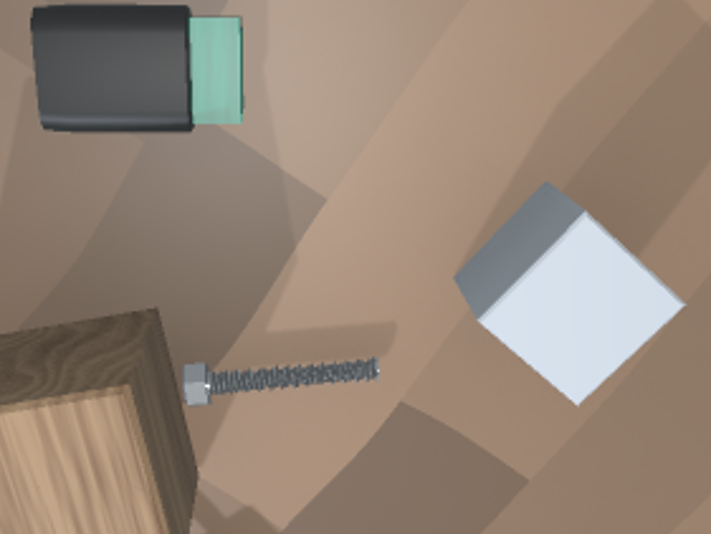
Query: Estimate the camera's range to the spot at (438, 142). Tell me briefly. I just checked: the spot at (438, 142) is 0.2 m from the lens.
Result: Depth: 0.2 m.
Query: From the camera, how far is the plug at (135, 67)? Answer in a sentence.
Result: That's 0.179 m.
